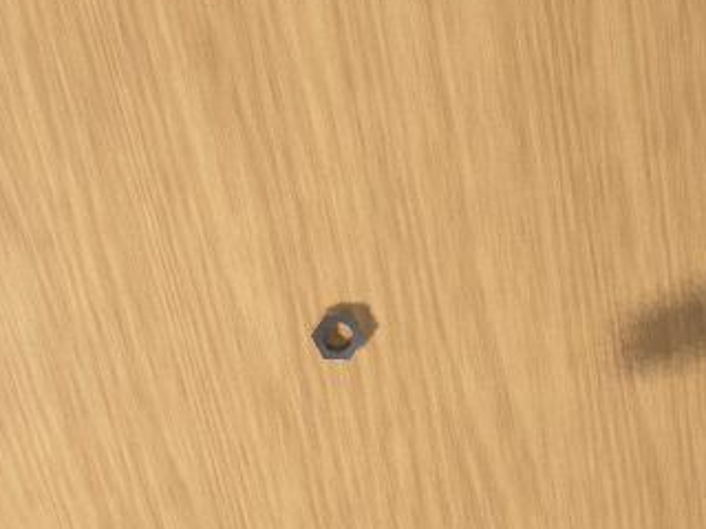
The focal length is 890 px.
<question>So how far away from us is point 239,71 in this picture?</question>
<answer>~24.1 centimeters</answer>
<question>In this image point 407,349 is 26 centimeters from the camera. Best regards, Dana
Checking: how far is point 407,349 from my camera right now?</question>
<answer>26 centimeters</answer>
